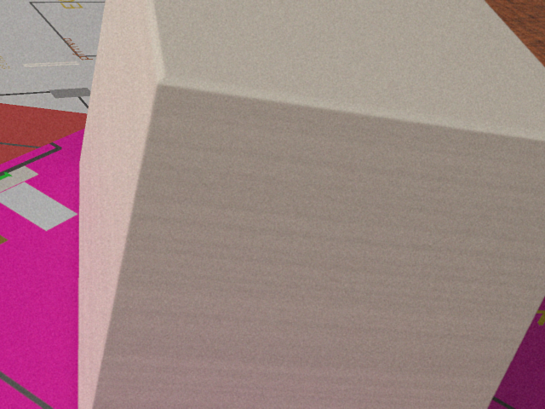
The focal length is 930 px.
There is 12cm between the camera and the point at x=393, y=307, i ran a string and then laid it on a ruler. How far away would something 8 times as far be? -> 96cm
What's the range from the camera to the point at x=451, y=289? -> roughly 12cm
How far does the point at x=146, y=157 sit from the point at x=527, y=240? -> roughly 5cm
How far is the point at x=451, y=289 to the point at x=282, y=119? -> roughly 3.5cm
